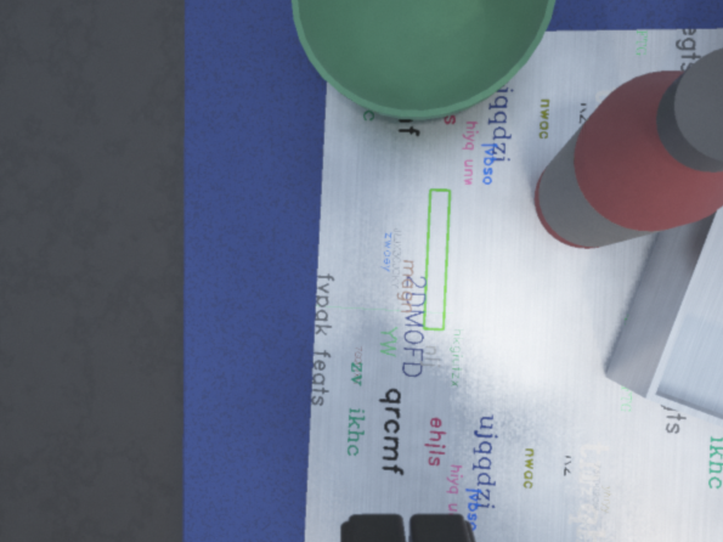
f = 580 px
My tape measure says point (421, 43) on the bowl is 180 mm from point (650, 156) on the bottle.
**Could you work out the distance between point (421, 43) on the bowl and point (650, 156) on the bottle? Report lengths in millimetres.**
It's 180 mm.

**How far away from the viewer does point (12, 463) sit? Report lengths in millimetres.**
1135 mm from the camera.

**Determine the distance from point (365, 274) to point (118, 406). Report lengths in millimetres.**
944 mm

